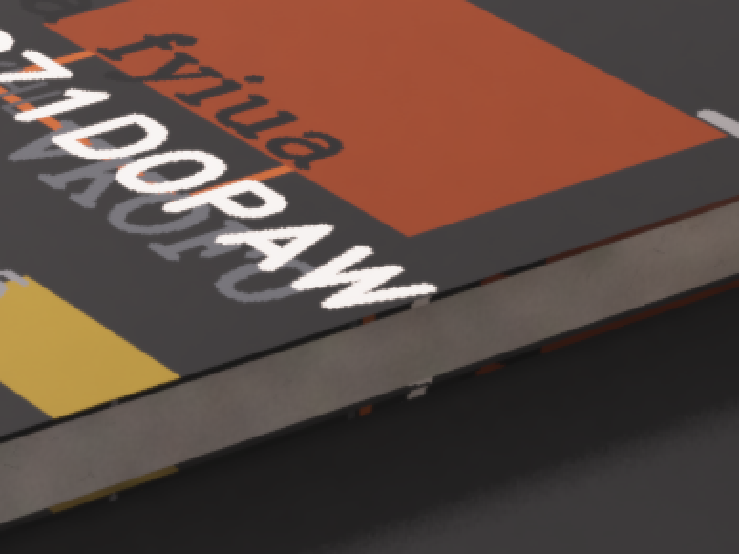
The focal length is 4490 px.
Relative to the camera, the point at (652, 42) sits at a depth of 24.4 inches.
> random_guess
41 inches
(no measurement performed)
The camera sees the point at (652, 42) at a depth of 24.4 inches.
